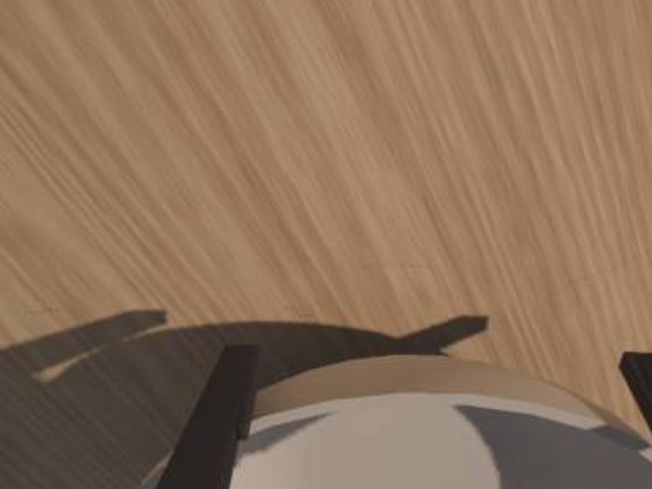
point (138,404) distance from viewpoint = 17.7 centimeters.
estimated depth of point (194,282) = 15.1 centimeters.
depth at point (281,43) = 11.5 centimeters.
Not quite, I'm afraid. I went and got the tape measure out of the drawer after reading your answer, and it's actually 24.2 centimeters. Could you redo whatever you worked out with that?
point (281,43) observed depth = 24.2 centimeters.
